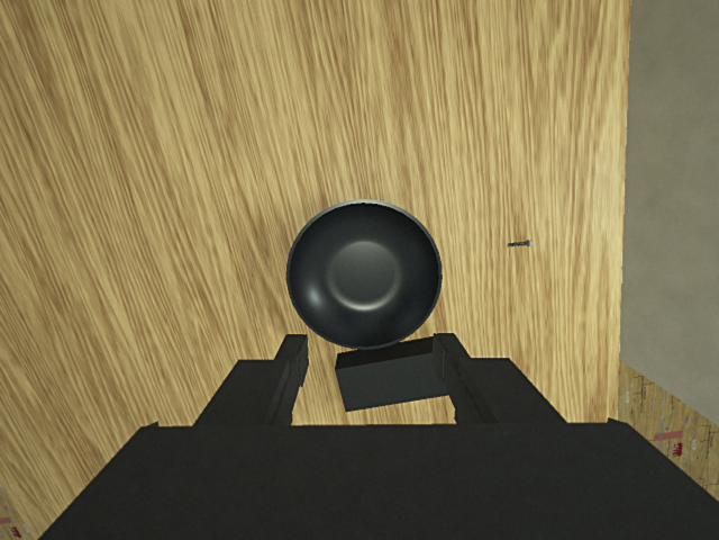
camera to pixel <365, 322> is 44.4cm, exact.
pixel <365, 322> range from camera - 44.4cm.
